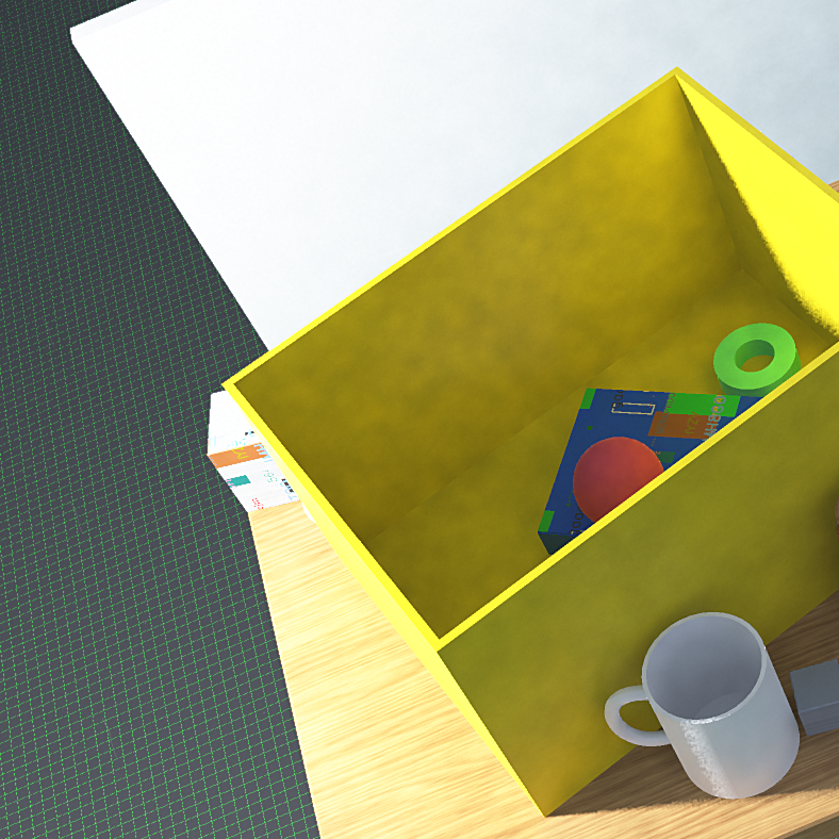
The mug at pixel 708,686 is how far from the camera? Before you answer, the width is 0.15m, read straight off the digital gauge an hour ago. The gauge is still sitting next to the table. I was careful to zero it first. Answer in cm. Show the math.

True span = 15.0 cm, as given
Opposite edges: (648, 652), (790, 765)
Apparent span = √((790 − 648)² + (765 − 652)²) = 181 px
Focal length ≈ 2090 px
Depth = focal length × true span / apparent span = 2090 × 15.0 / 181 = 173.2 cm
